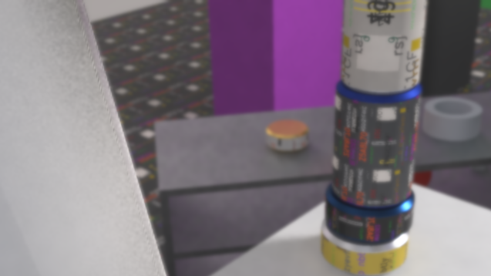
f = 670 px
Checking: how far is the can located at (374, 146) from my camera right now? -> Approximately 57.4 centimeters.
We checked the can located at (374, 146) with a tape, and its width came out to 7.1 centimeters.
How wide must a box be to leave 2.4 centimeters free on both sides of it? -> 11.9 centimeters.
